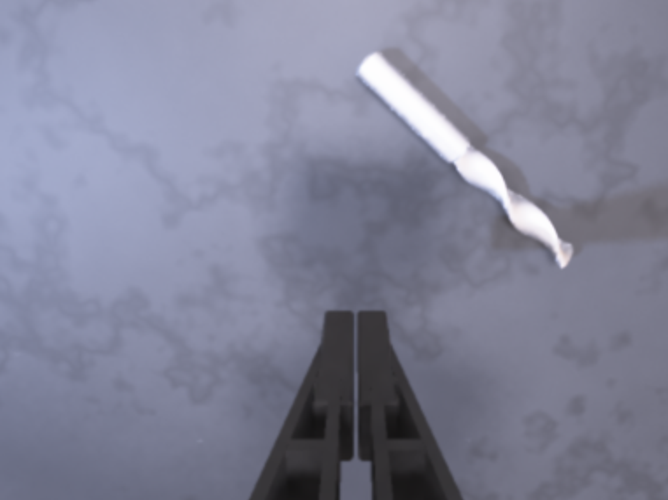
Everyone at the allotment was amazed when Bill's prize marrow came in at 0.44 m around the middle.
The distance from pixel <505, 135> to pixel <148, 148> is 0.119 m.
